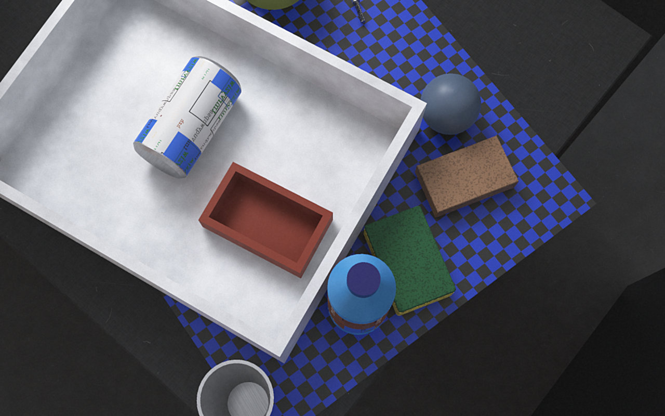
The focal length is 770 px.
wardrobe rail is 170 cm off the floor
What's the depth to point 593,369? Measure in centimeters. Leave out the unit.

130.7

